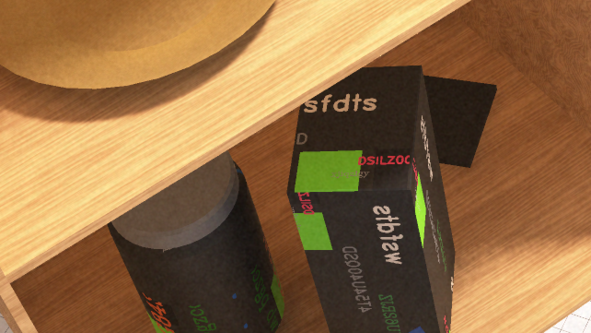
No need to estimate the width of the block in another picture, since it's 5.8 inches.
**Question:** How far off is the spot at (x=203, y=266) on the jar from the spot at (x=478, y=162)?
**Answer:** 9.2 inches

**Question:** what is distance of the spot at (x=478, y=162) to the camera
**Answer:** 38.6 inches

